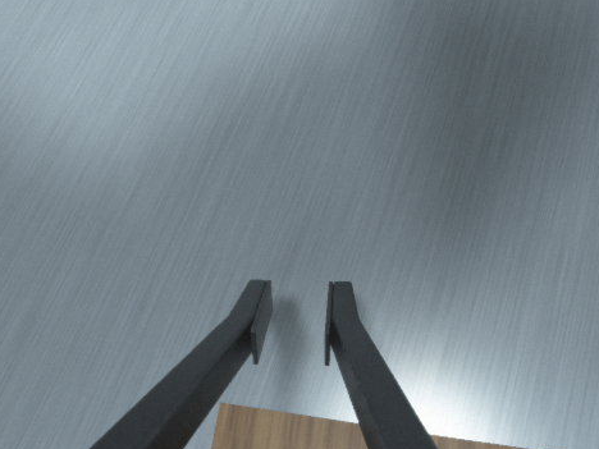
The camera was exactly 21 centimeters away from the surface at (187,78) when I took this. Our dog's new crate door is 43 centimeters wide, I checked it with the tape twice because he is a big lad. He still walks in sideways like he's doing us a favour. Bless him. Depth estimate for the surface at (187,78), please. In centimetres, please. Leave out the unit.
21
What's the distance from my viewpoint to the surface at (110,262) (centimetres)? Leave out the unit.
18.8
